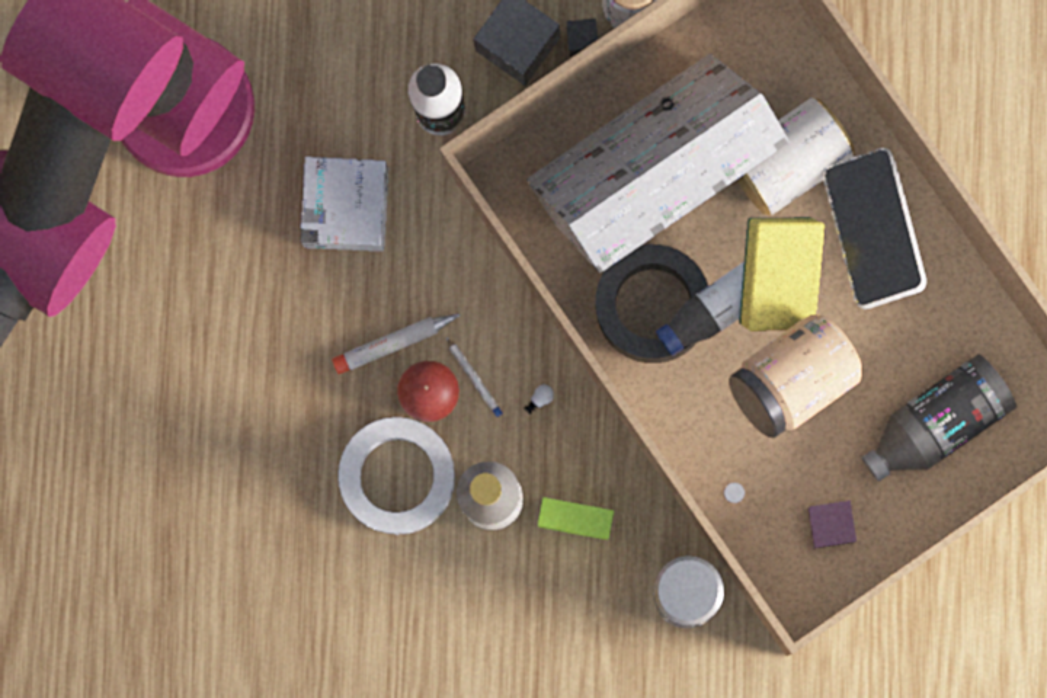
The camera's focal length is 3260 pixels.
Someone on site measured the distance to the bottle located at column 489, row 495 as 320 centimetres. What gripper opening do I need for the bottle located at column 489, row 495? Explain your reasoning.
Distance = 320.0 cm, as given
Edge pixels: (465, 470), (514, 519)
Size in the image = √((514 - 465)² + (519 - 470)²) = 69 px
True size = distance × size in the image / focal length = 320.0 × 69 / 3260 = 6.8 cm
